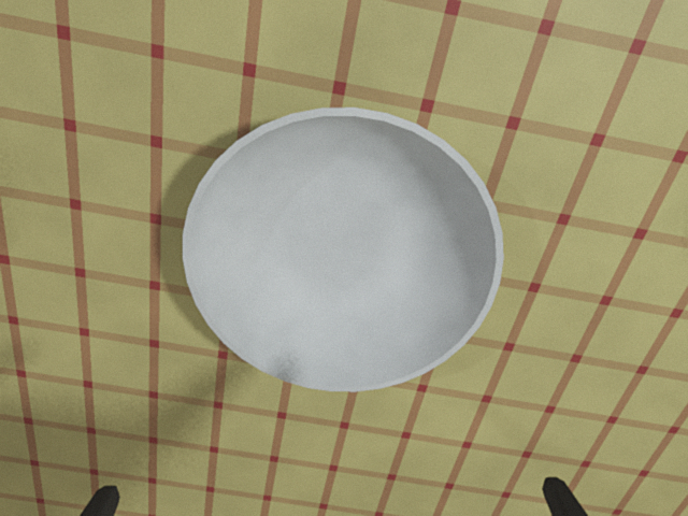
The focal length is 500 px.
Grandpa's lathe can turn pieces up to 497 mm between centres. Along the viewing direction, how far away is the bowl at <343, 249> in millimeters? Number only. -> 248
